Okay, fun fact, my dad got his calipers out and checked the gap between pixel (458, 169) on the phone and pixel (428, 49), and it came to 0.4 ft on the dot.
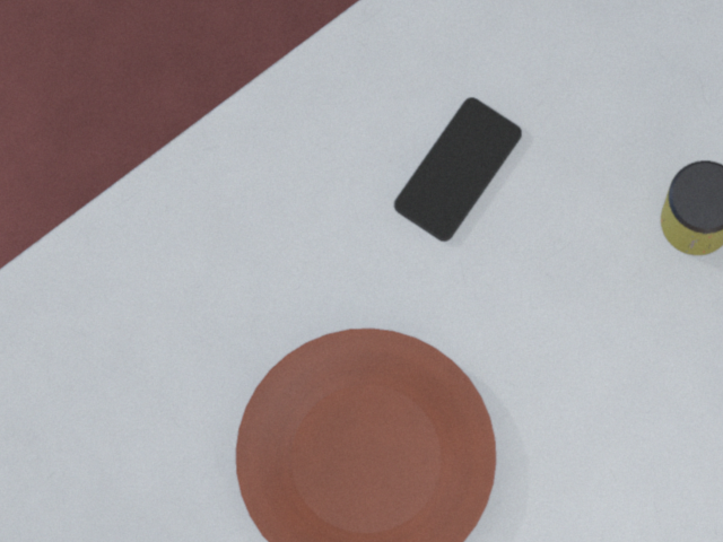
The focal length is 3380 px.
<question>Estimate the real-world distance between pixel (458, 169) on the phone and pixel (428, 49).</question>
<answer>0.4 ft.</answer>
